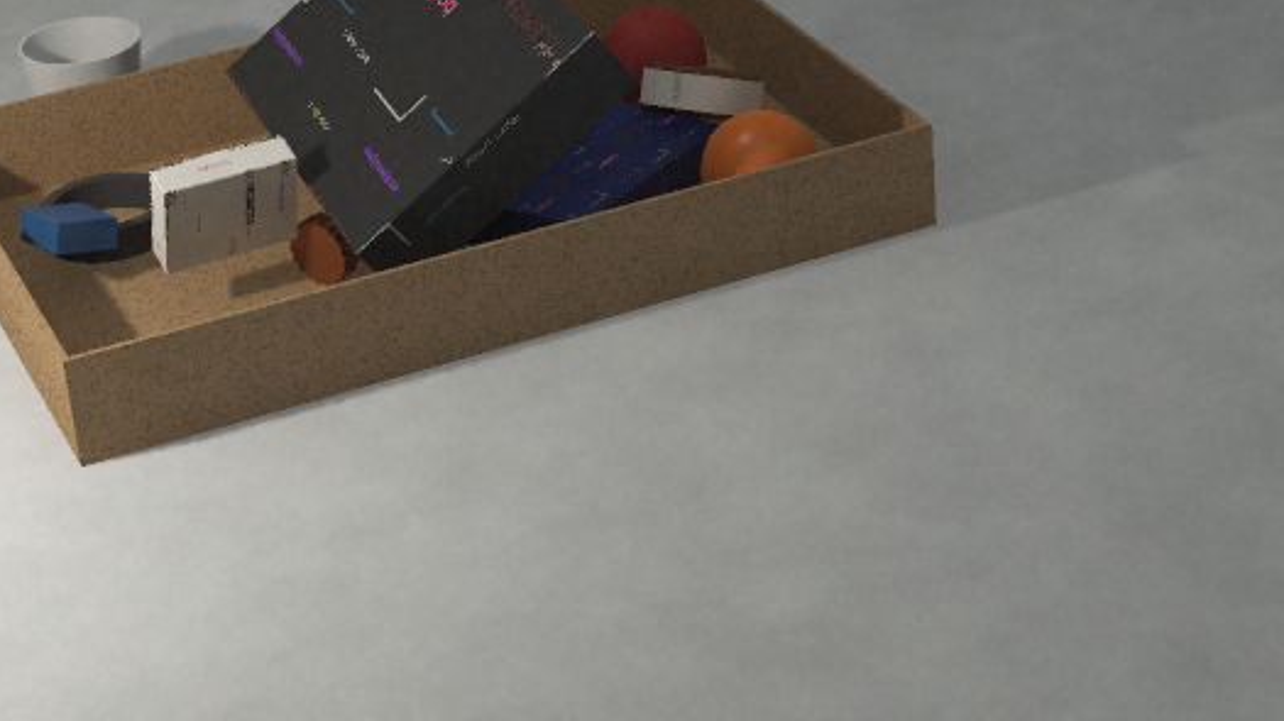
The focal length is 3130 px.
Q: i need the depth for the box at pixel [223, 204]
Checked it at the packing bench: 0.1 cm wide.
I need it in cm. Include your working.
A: 0.1 cm can't be right, so I'll go by the picture.
Real span ~ 9.7 cm
Edges: (153, 223), (295, 185)
Span in the image = sqrt((295 - 153)**2 + (223 - 185)**2) = 147 px
Depth = focal length * real span / span in the image = 3130 * 9.7 / 147 = 206.5 cm
